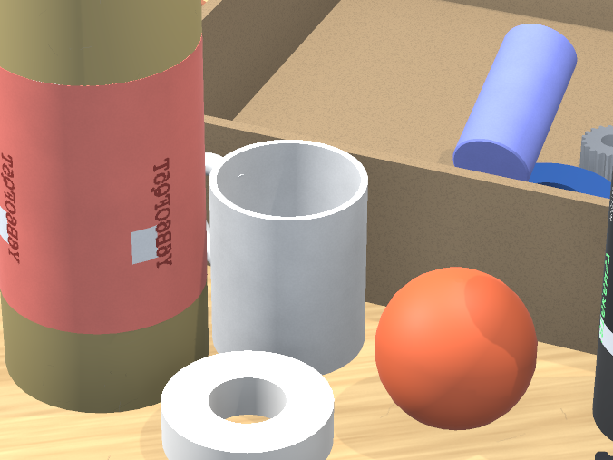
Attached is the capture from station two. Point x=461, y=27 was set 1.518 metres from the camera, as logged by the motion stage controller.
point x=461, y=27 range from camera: 1.518 metres
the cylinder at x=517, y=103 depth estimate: 1.282 metres
